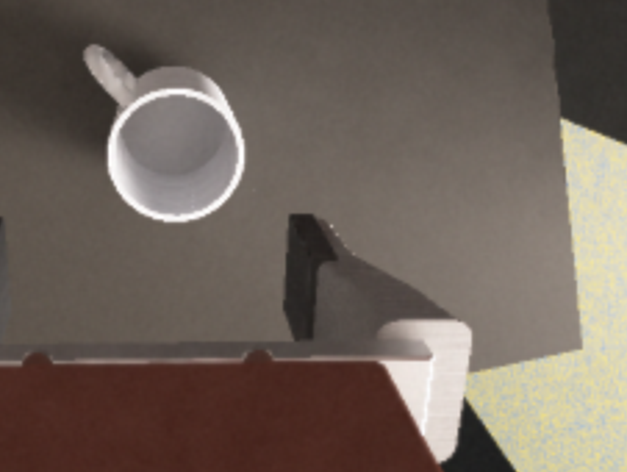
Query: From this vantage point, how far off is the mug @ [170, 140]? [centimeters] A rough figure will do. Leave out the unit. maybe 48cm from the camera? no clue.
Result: 49
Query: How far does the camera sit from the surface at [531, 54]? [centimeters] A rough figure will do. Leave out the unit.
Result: 52
